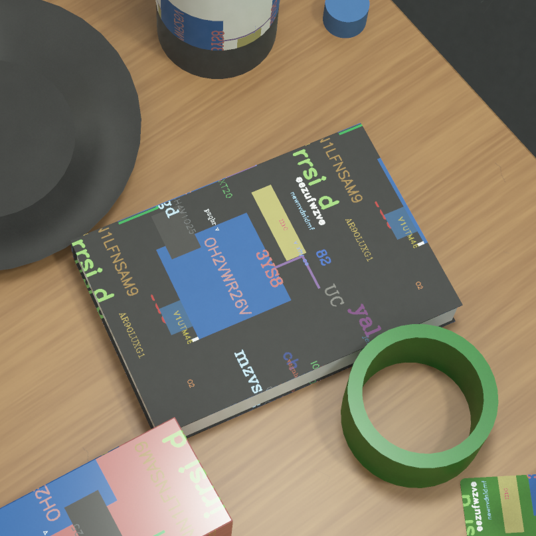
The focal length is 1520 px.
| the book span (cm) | 21.9 |
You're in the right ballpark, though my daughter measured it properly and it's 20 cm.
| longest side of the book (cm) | 20 |
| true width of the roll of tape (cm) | 8.5 |
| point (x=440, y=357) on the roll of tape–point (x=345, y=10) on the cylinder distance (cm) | 24.6 |
